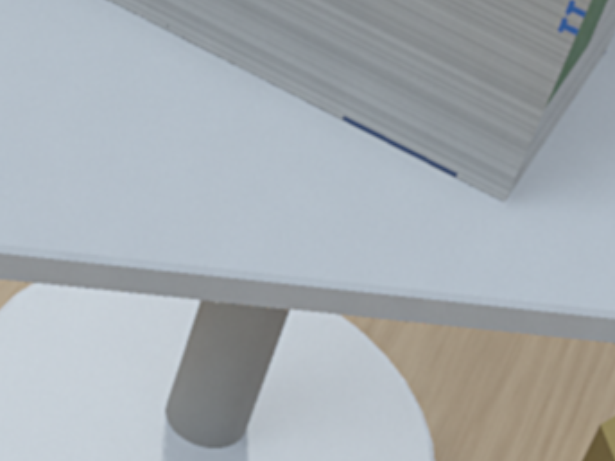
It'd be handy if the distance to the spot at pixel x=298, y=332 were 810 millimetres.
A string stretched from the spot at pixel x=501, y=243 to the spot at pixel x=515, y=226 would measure 6 millimetres.
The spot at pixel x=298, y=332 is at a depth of 602 millimetres.
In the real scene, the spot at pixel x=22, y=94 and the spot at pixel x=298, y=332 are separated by 198 millimetres, point to point.
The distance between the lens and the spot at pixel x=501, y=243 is 422 millimetres.
